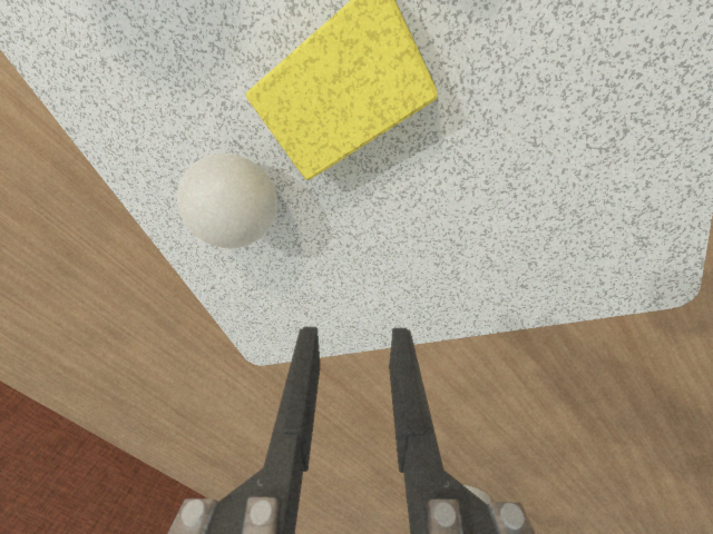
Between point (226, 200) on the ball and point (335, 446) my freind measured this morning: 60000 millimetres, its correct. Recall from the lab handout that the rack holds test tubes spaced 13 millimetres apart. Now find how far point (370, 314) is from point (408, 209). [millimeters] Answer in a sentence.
That's roughly 116 millimetres.
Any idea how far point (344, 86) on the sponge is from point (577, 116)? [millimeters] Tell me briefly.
Just about 142 millimetres.
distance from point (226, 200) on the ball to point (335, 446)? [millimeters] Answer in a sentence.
About 411 millimetres, going by the photo. Is 60000 millimetres a typo?
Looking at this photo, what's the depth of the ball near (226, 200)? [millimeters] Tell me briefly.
About 209 millimetres.
